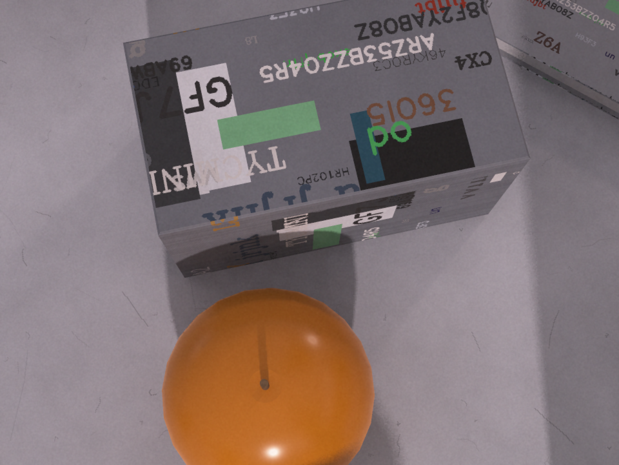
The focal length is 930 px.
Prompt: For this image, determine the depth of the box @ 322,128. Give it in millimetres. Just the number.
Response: 295

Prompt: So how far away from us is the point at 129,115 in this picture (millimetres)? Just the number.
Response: 370

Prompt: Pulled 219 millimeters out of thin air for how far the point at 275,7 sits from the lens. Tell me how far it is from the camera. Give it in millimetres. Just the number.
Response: 382

